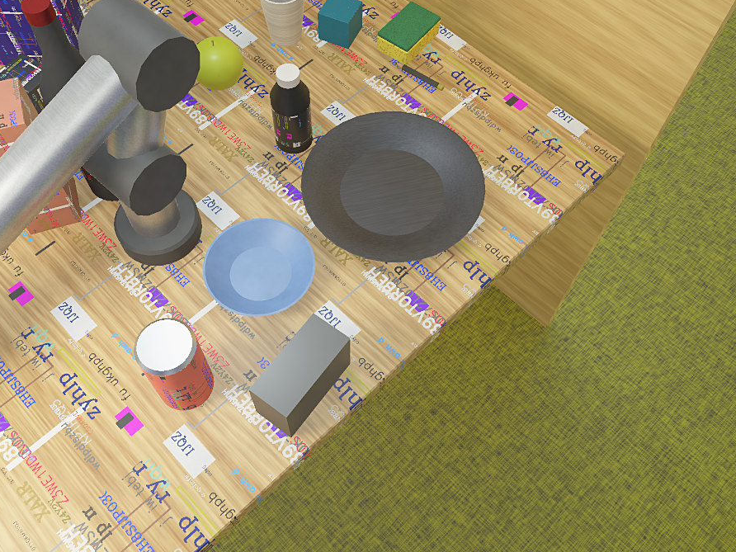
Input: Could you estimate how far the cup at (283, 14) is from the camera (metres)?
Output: approximately 1.066m
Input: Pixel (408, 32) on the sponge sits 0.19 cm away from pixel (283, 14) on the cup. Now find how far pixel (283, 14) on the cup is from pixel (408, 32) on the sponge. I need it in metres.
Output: About 0.187m, going by the photo. Is 0.19 cm a typo?
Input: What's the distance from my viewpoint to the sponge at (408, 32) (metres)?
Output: approximately 1.104m
